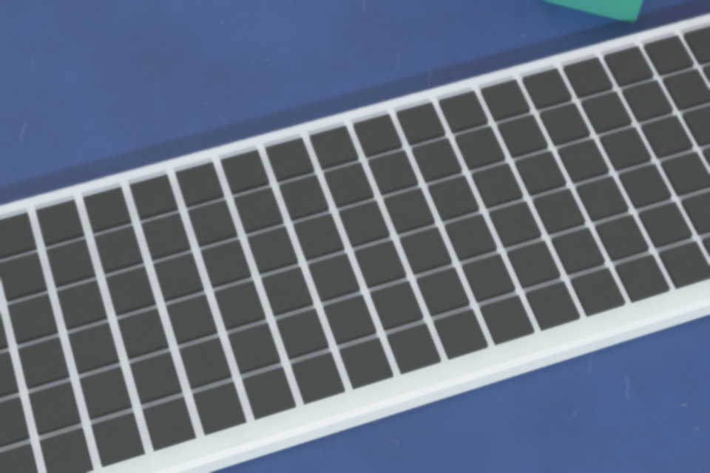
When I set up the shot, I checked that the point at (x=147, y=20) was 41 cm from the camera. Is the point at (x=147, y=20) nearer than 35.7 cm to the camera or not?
No
